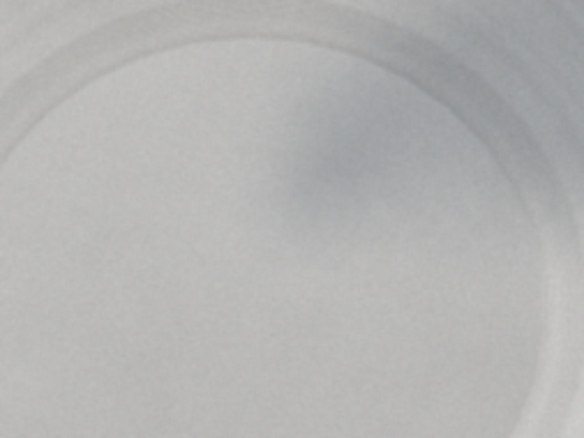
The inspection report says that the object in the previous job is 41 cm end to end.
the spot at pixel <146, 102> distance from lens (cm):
25.8
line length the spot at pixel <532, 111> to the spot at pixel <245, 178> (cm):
7.1
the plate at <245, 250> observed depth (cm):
26.9
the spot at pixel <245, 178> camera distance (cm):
26.4
